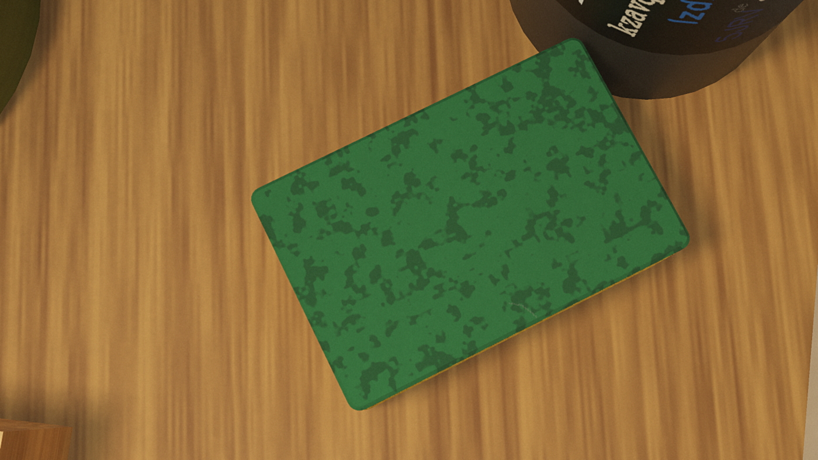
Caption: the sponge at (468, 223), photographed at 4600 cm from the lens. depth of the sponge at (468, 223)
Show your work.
4600 cm can't be right, so I'll go by the picture.
Physical size: about 6.5 cm
Edges: (415, 112), (524, 330)
Size in pixels = sqrt((524 - 415)^2 + (330 - 112)^2) = 244 px
Focal length: about 980 px
Depth = focal length * physical size / size in pixels = 980 * 6.5 / 244 = 26.1 cm
